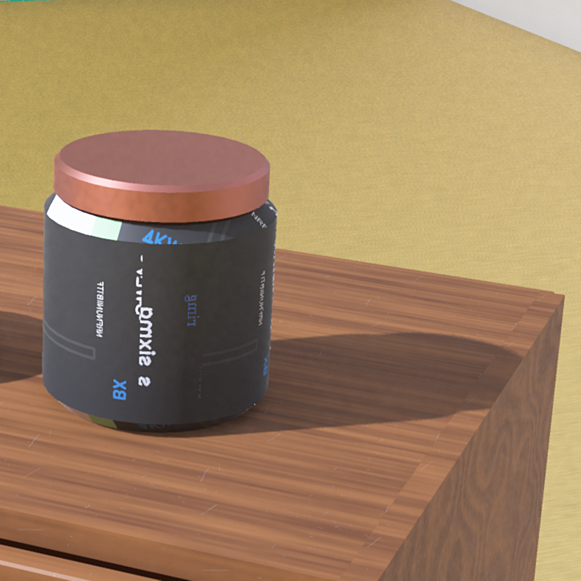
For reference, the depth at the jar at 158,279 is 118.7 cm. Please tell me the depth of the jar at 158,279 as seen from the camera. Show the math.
Distance ≈ 118.7 cm (given)
No estimate is needed, so the answer is 118.7 cm.
